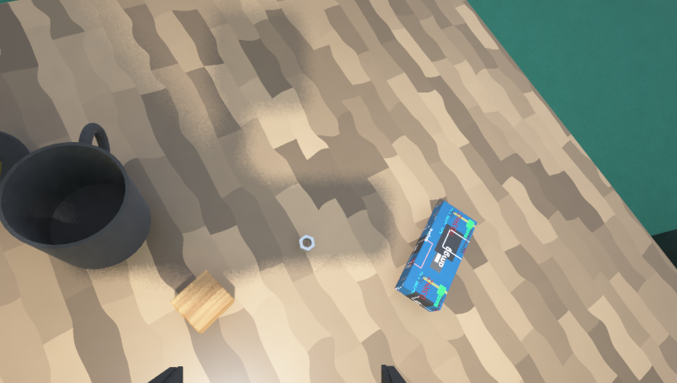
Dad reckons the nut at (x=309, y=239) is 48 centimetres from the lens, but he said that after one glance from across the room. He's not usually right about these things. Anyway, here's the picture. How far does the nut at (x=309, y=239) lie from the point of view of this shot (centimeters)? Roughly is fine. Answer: The depth is 42 centimetres.
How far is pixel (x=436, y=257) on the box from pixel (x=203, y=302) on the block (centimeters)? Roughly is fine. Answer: About 25 centimetres.
